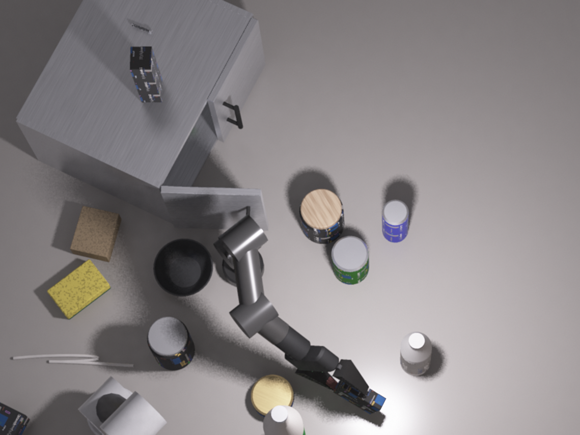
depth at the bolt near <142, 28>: 3.62 metres
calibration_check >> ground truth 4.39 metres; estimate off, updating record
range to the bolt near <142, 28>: 4.39 metres
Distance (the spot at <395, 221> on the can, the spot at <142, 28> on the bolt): 0.77 metres
